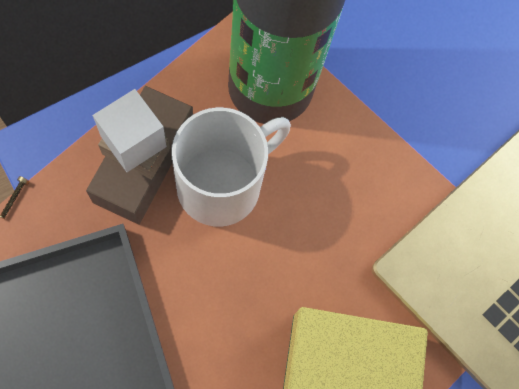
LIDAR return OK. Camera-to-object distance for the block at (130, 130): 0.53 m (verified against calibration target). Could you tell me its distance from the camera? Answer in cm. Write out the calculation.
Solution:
Distance from the camera = 53.0 cm (your figure)
No estimate is needed, so the answer is 53.0 cm.
